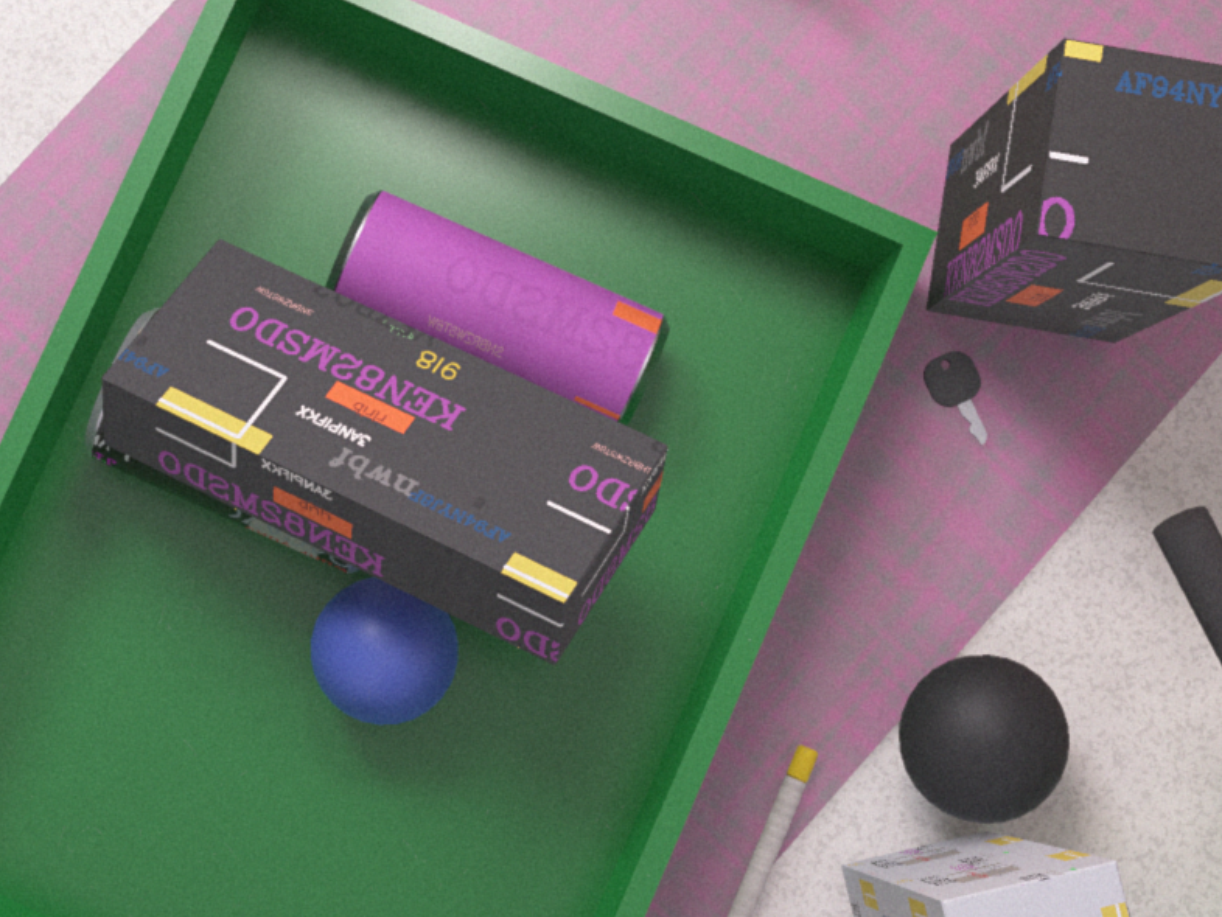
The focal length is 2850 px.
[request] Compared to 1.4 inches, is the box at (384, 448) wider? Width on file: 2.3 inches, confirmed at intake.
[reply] yep
